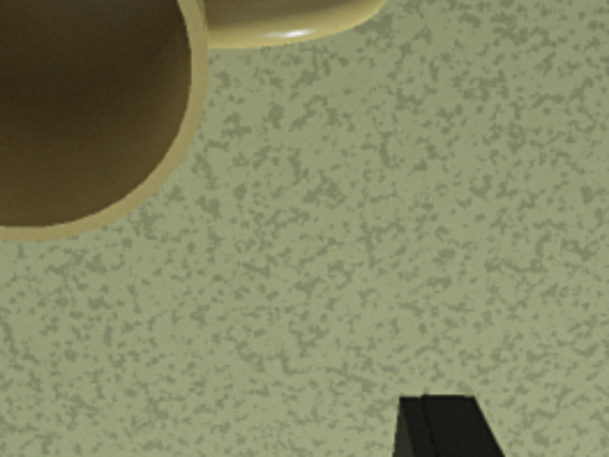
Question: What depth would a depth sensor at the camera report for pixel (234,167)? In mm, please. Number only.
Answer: 317

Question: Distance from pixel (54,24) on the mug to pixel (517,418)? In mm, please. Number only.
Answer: 169

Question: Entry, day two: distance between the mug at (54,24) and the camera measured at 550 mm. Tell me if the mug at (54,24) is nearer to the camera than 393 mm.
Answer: No

